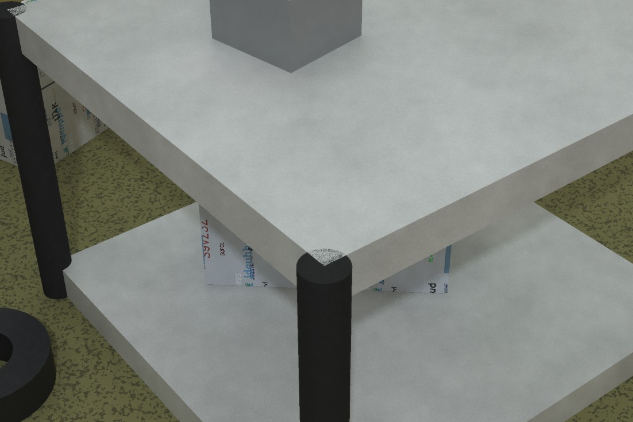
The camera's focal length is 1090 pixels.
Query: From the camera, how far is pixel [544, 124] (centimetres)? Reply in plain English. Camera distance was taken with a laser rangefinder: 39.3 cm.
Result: Based on your figure, 39.3 cm.
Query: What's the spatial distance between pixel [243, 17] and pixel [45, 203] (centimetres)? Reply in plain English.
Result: Straight line: 15.6 cm.
